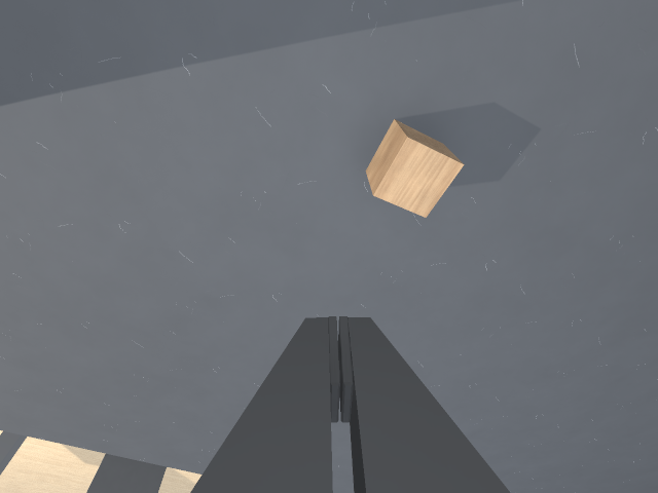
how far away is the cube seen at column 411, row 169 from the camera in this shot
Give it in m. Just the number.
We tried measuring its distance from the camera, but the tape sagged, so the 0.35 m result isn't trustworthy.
0.26
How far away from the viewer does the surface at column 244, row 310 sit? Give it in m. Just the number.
0.42
